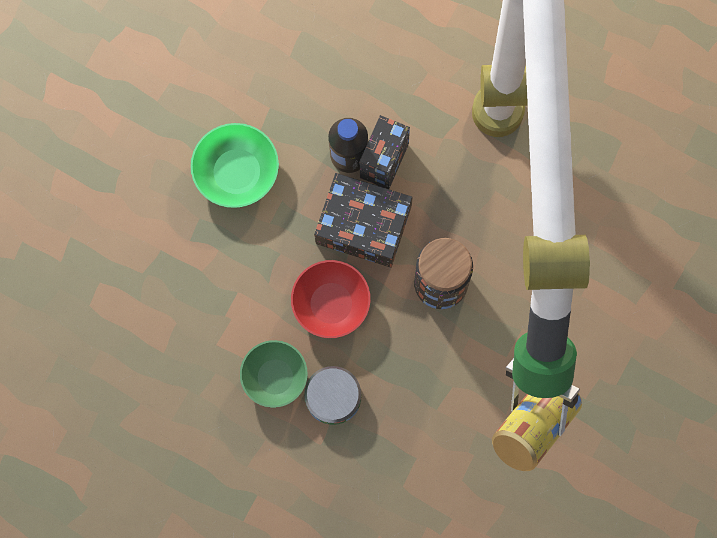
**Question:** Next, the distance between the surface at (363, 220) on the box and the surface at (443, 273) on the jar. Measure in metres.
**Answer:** 0.17

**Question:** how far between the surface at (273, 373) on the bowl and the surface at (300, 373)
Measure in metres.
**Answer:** 0.04

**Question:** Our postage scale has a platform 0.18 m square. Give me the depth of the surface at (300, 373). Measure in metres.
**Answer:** 2.07

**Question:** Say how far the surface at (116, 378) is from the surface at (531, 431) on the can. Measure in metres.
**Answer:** 0.7

